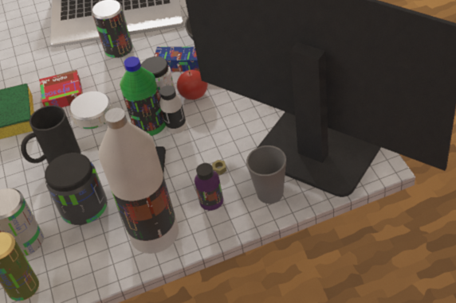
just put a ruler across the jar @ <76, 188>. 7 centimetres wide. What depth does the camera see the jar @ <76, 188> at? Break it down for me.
Physical span = 7.0 cm (from the question)
Endpoints: (53, 199), (98, 178)
Apparent span = √((98 - 53)² + (199 - 178)²) = 50 px
Focal length ≈ 720 px
Depth = focal length × physical span / apparent span = 720 × 7.0 / 50 = 100.8 cm
